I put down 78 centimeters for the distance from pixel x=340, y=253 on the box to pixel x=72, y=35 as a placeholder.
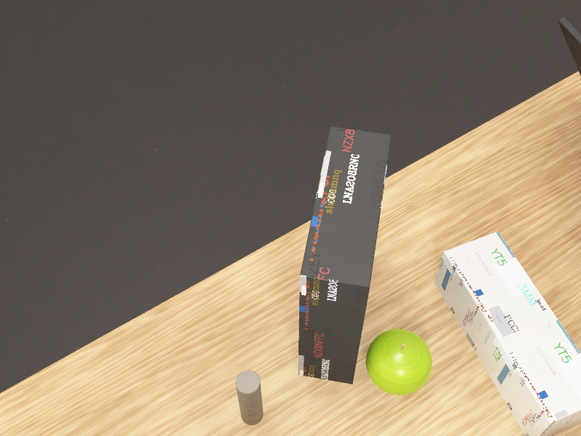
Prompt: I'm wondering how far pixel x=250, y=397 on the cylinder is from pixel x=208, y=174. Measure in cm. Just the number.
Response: 116.6

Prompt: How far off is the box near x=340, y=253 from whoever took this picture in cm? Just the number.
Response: 62.4

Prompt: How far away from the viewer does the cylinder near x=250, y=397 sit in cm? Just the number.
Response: 69.1

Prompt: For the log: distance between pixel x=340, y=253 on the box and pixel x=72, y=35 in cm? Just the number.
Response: 169.5

